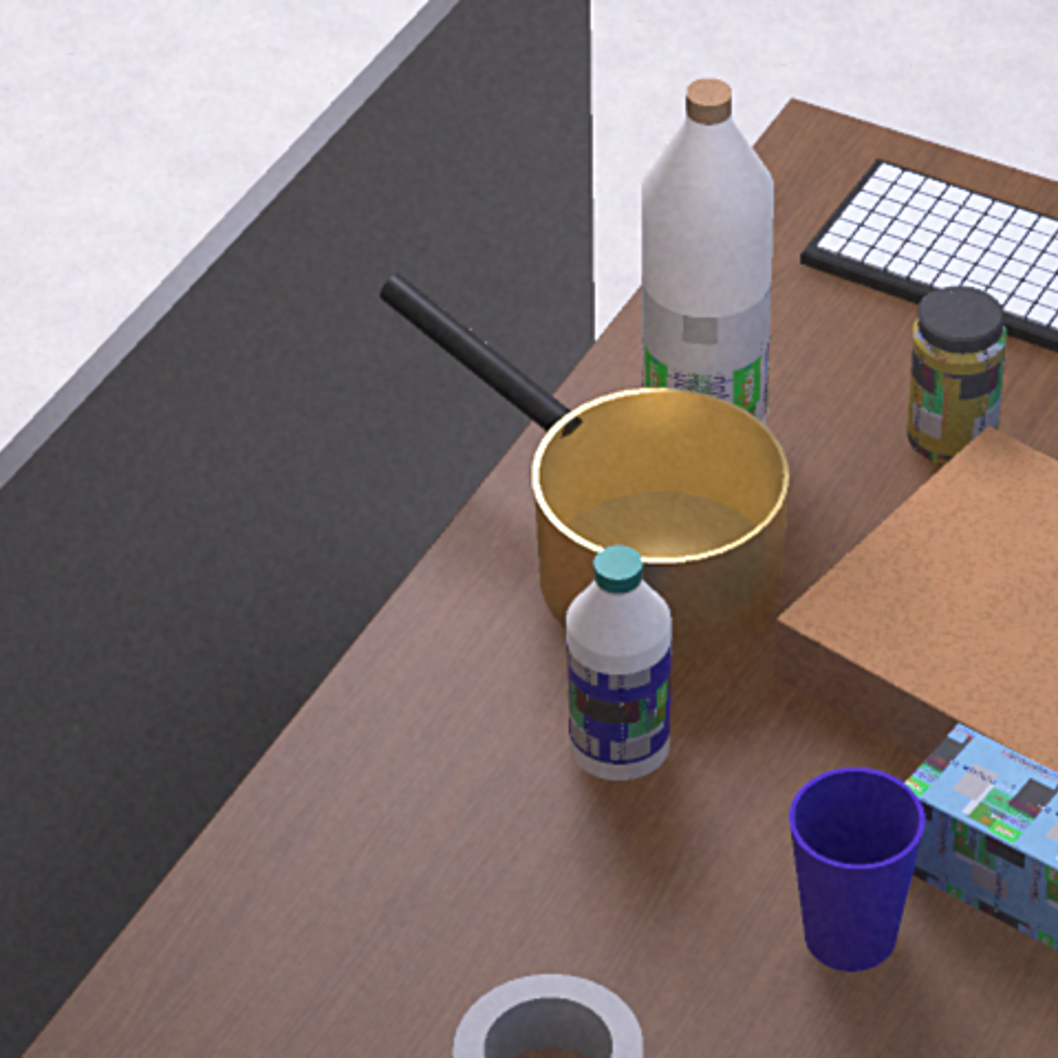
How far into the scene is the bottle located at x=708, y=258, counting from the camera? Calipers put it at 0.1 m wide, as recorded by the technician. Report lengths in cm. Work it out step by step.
Actual size ~ 10.0 cm, as given
Opposite edges: (642, 251), (770, 251)
Size in pixels = 770 - 642 = 128 px
Focal length ~ 3830 px
Depth = focal length * actual size / size in pixels = 3830 * 10.0 / 128 = 299.2 cm
